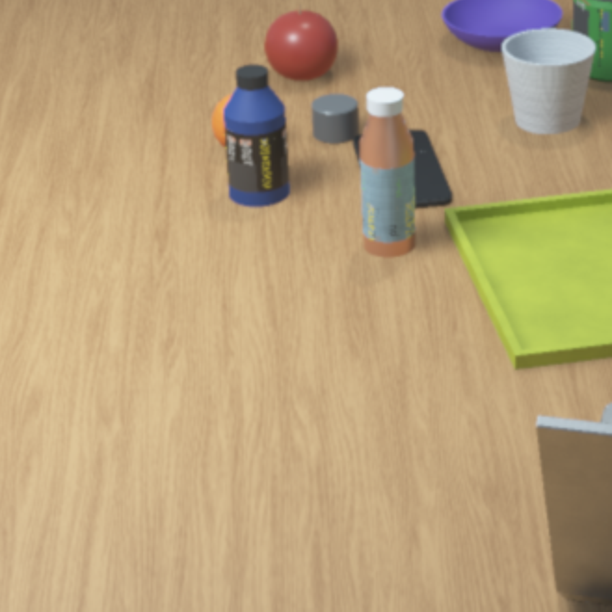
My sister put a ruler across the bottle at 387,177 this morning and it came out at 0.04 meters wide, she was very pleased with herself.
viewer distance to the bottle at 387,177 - 1.49 meters
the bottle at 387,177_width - 0.04 meters
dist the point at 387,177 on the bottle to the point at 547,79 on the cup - 0.25 meters
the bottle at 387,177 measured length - 0.13 meters
